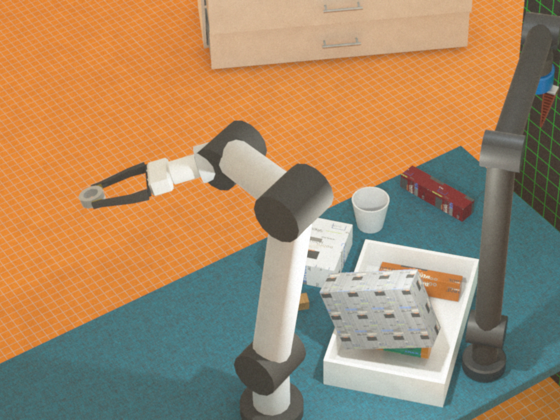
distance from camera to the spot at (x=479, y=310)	3.72 meters
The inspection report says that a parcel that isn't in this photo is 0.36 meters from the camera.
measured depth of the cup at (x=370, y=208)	4.2 meters
